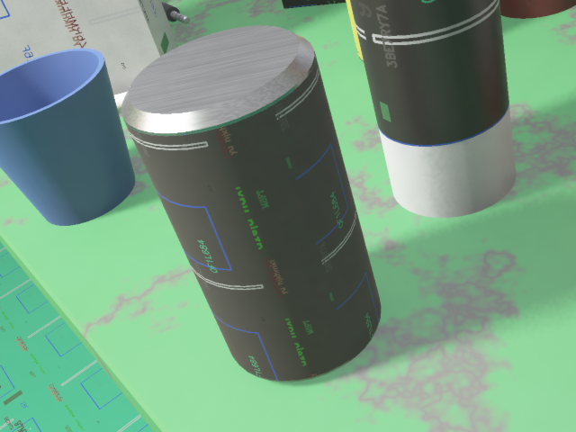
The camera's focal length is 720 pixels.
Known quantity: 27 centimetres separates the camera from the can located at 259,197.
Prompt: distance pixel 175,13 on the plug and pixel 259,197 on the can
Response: 55.1 centimetres.

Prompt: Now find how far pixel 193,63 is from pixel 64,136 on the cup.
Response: 19.5 centimetres.

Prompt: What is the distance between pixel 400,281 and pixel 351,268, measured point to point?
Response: 6.7 centimetres.

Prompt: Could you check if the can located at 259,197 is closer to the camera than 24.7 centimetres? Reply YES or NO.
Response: NO.

